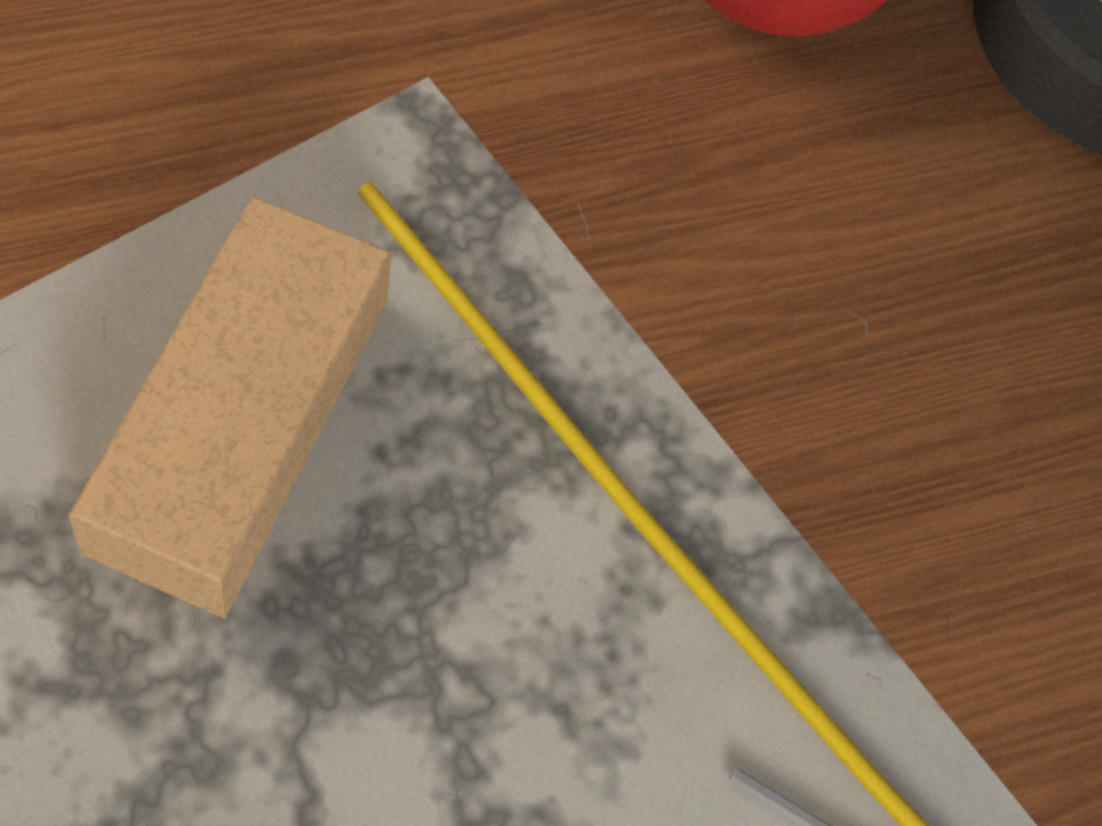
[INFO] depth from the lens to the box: 45.7 centimeters
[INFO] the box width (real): 4.8 centimeters
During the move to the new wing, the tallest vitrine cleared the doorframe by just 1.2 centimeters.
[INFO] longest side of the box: 10.8 centimeters
